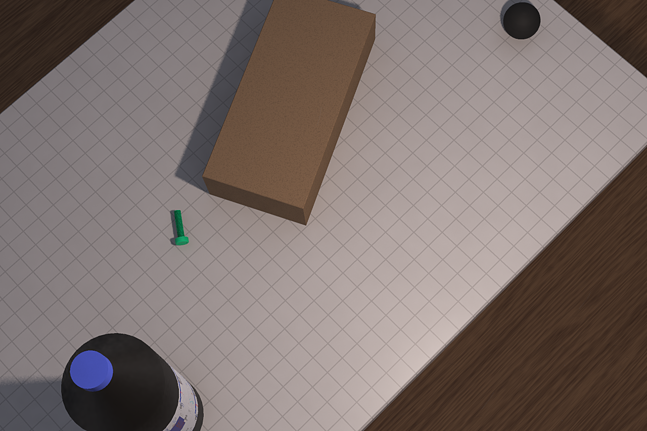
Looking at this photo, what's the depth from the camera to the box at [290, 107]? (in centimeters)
114 cm
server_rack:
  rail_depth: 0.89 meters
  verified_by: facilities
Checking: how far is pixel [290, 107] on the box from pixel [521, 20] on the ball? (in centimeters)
28.6 cm
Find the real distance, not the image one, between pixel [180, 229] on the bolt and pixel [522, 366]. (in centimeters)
91 cm
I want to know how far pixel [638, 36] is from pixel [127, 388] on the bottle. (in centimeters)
151.6 cm
